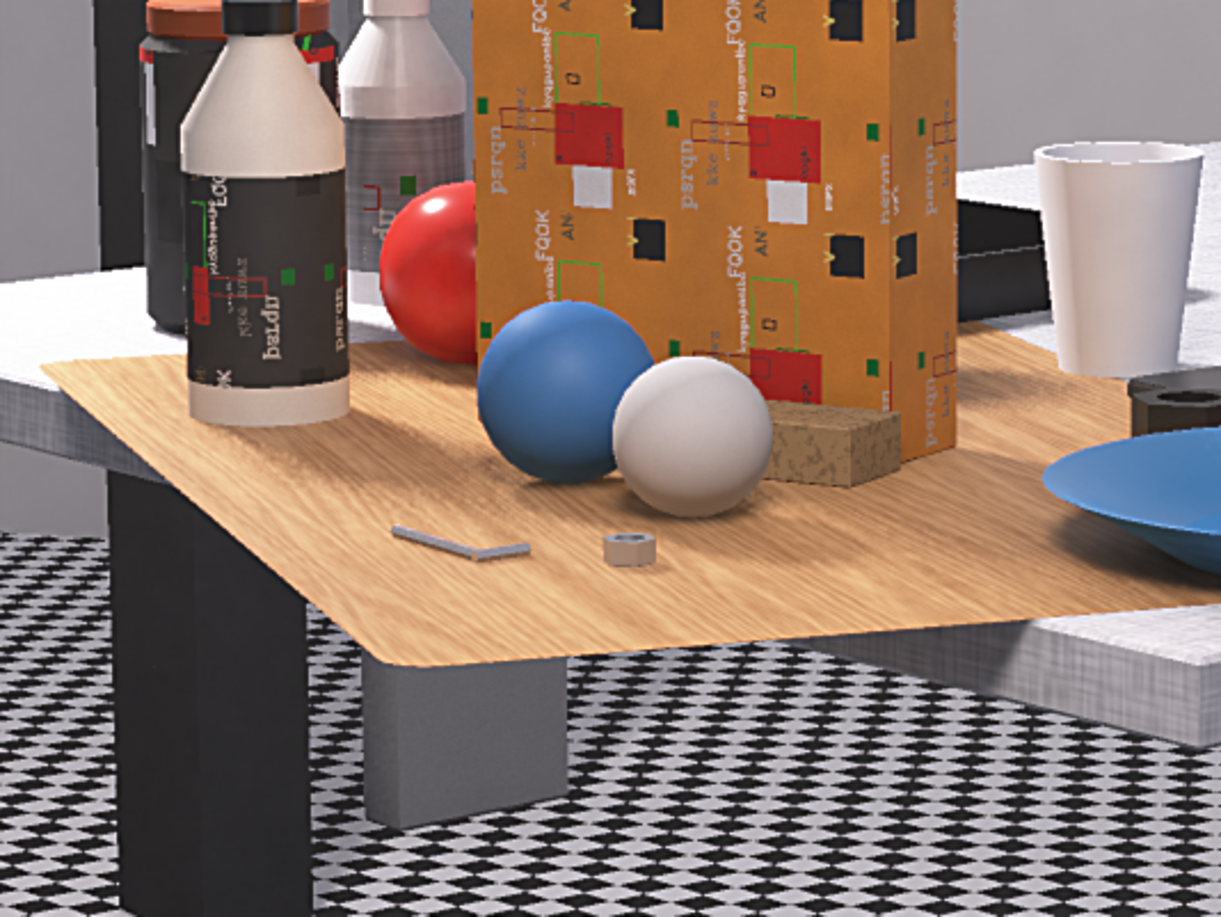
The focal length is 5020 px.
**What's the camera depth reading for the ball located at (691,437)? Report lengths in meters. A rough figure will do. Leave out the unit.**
1.7

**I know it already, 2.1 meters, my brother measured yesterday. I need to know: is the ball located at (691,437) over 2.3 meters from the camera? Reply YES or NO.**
NO

